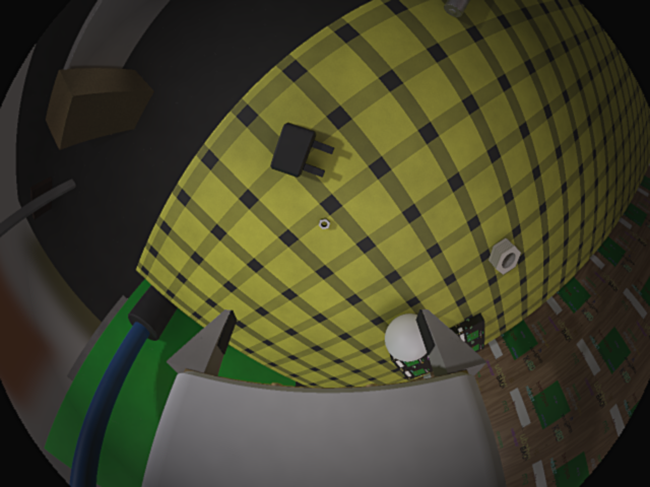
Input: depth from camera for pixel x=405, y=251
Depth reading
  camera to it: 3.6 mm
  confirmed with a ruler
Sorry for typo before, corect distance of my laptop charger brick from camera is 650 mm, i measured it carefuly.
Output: 3.6 mm can't be right. It looks like about 233 mm.
